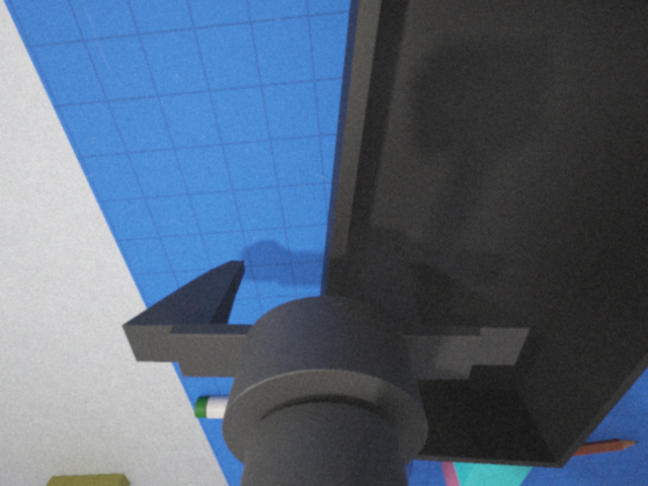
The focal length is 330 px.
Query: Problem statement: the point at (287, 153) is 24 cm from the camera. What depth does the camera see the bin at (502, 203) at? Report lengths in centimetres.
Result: About 25.3 cm.
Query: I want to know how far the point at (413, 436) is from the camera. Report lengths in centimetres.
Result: About 12.5 cm.
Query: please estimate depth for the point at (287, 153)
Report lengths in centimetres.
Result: 24 cm.
